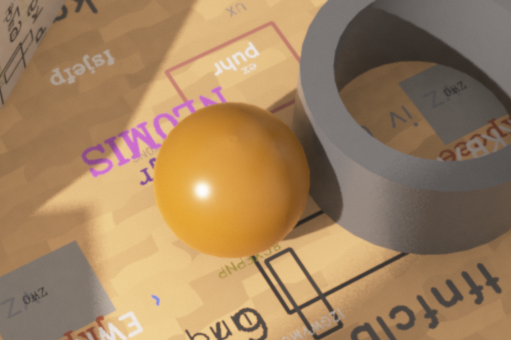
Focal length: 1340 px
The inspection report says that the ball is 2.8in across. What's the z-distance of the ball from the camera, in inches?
roughly 23.2in
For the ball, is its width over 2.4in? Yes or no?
yes
